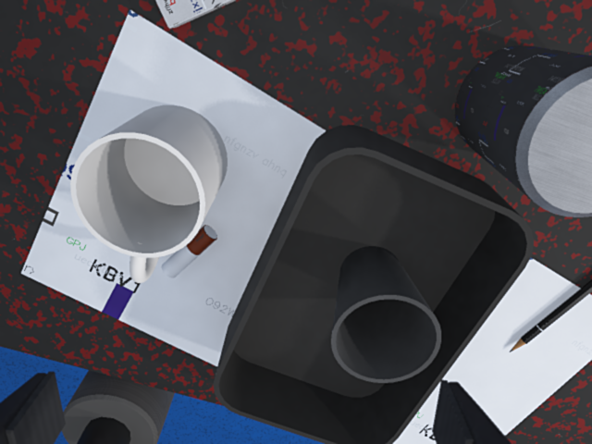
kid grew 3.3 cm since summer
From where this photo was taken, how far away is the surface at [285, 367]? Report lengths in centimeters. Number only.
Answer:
41
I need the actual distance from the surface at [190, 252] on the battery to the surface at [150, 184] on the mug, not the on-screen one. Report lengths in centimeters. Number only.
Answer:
5.8
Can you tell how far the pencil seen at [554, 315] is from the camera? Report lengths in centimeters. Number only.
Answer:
37.6
